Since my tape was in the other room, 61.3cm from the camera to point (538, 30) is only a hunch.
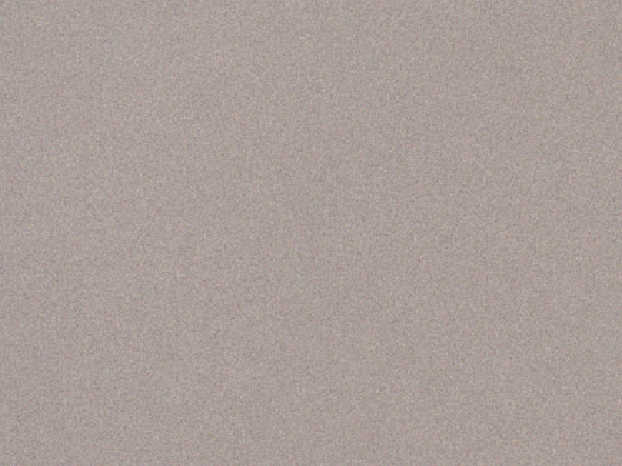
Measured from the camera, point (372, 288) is 53.8cm away.
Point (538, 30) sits 55.3cm from the camera.
